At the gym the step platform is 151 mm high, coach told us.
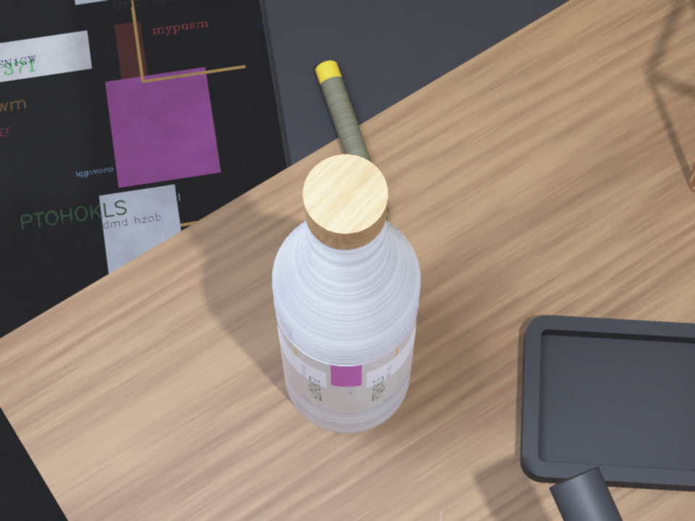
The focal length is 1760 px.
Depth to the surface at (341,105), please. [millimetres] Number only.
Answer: 871
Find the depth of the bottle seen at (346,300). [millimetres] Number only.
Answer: 672
